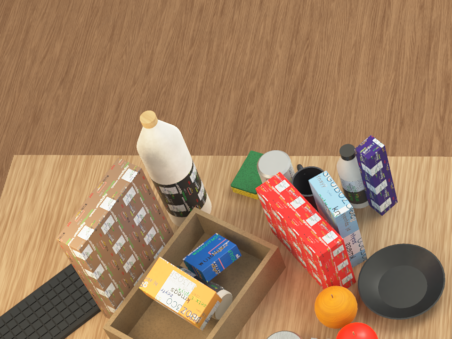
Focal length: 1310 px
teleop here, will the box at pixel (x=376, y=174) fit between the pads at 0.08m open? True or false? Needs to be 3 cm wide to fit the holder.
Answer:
true
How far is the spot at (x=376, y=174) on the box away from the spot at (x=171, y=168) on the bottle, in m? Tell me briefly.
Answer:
Straight line: 0.38m.
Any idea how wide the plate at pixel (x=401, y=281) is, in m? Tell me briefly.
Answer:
Close to 0.16m.
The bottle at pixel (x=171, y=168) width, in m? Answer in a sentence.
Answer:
I'd say 0.09m.
